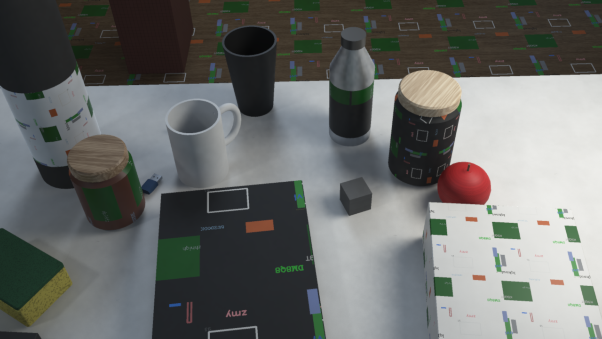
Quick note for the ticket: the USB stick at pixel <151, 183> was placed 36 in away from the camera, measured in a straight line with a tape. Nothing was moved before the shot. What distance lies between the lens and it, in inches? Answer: The range from the camera to the USB stick at pixel <151, 183> is 36 in.
